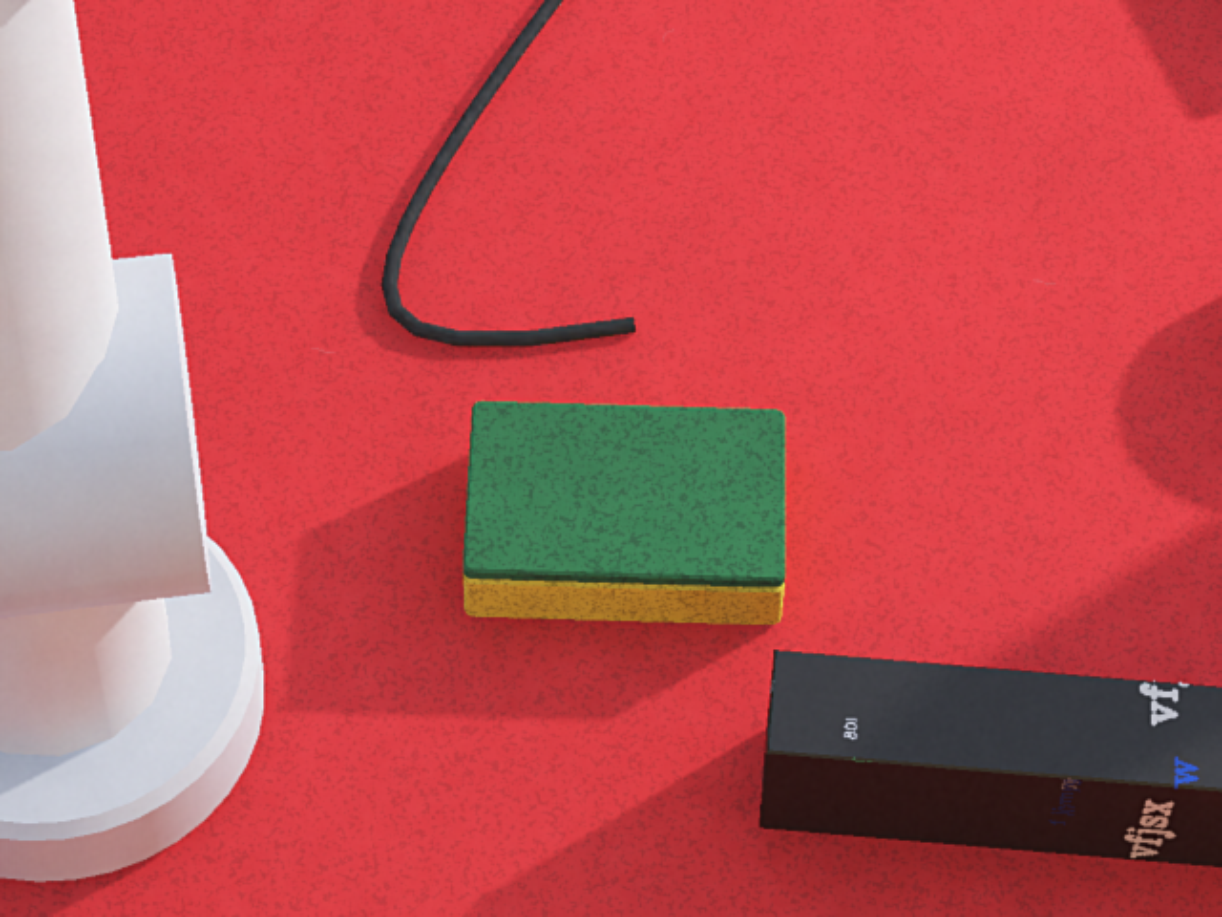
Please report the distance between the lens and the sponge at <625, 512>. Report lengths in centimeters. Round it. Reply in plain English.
Estimated at 119 cm.
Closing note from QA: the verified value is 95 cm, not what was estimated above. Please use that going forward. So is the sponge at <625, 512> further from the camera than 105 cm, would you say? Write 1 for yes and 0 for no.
0
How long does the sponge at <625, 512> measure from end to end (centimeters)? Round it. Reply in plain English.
It's 8 cm long.
